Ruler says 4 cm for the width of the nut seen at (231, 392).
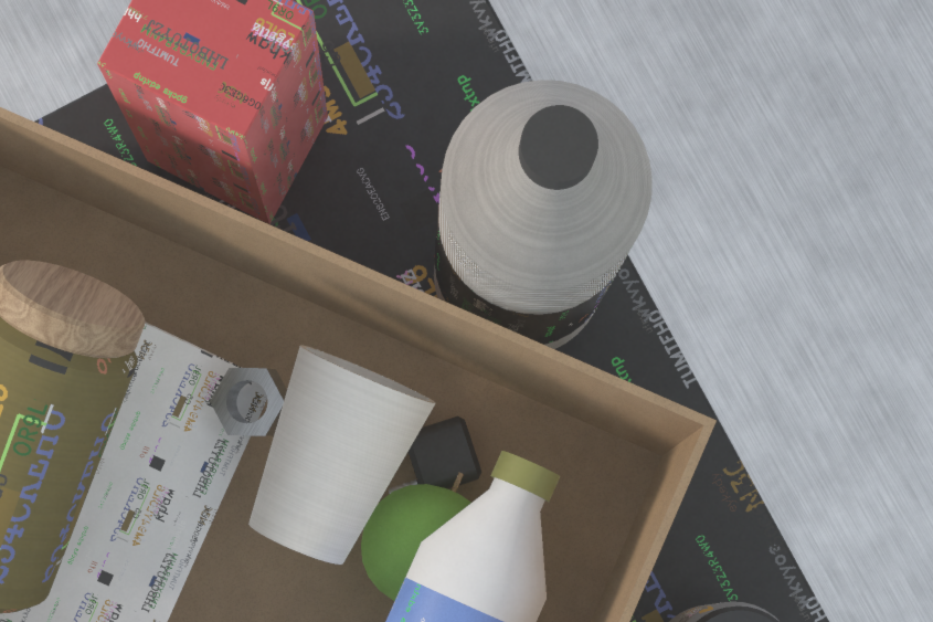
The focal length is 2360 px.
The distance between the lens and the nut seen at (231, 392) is 129 cm.
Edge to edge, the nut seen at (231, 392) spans 4 cm.
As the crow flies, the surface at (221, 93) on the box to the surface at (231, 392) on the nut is 19 cm.
